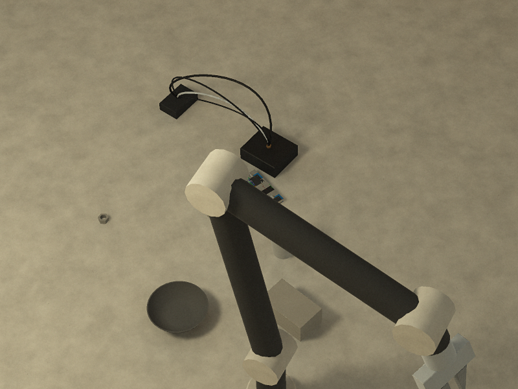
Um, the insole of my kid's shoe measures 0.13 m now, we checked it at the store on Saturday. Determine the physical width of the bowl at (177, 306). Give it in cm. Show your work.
Distance from the camera ≈ 344.8 cm
Edges: (157, 326), (197, 286)
Size in the image = sqrt((197 - 157)^2 + (326 - 286)^2) = 57 px
Focal length ≈ 1330 px
Physical size = distance from the camera * size in the image / focal length = 344.8 * 57 / 1330 = 14.8 cm
